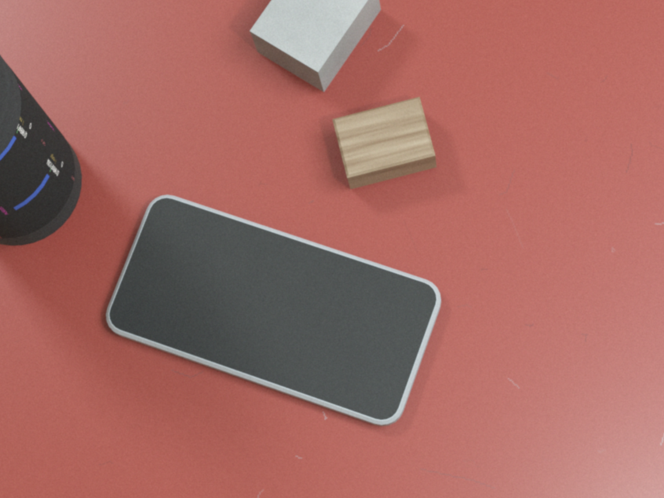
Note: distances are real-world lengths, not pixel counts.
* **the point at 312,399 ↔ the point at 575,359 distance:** 12.5 cm
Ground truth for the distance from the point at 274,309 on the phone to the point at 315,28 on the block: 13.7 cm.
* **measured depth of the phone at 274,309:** 83 cm
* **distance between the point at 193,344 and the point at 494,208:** 15.9 cm
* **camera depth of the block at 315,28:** 84.1 cm
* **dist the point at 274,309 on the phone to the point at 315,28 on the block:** 13.7 cm
